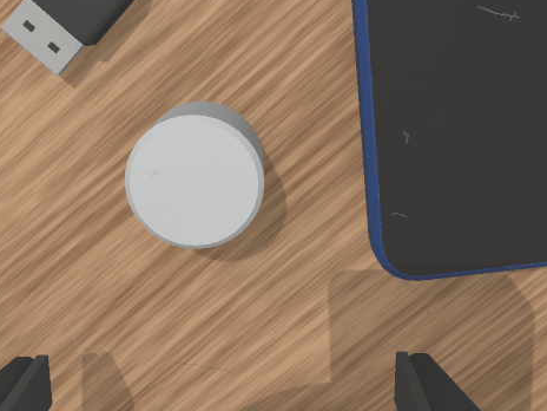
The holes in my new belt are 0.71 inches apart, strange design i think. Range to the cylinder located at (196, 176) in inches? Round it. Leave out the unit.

5

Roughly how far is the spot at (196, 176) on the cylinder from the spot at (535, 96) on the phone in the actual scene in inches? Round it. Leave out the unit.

3

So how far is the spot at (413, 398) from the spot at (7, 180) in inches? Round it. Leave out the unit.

4

